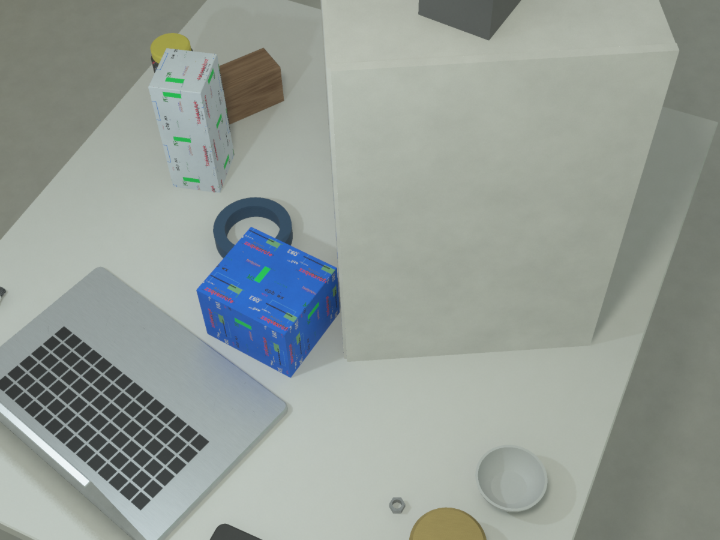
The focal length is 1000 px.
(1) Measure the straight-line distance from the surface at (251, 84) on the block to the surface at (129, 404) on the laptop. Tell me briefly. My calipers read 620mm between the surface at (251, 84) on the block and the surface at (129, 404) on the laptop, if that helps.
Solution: The stated value is 620mm.
